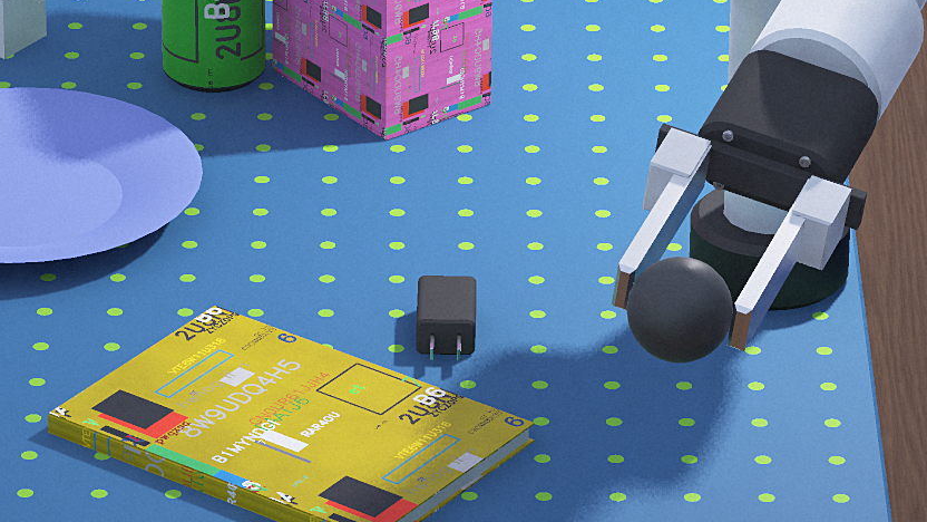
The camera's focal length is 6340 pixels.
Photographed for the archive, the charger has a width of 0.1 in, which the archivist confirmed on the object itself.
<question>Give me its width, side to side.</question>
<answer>I think there's been a mix-up: it looks like 0.1 ft, not 0.1 in.</answer>
